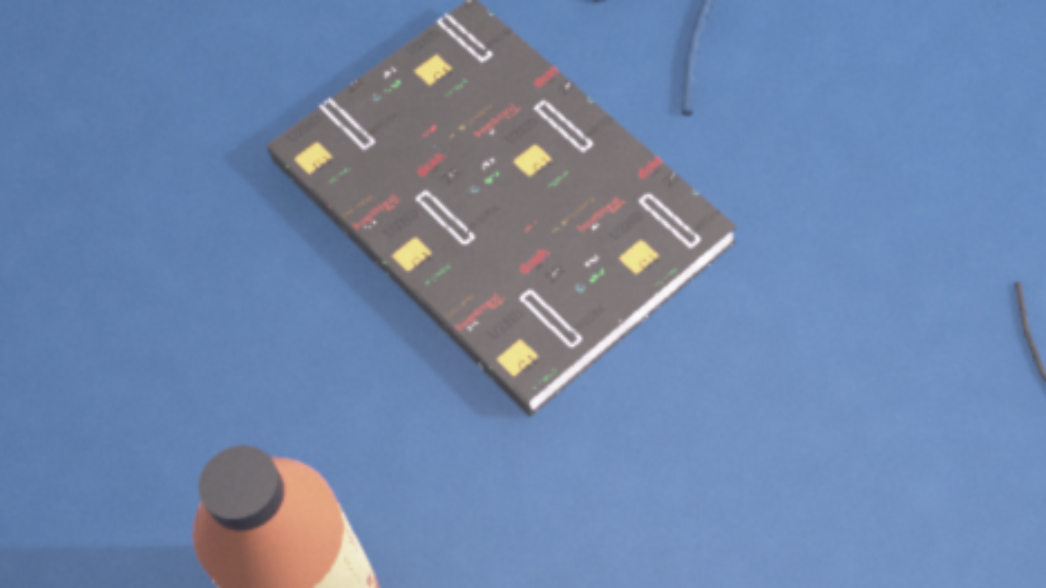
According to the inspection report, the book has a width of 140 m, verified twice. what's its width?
140 m can't be right. It looks like about 143 millimeters.
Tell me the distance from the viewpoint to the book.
850 millimeters
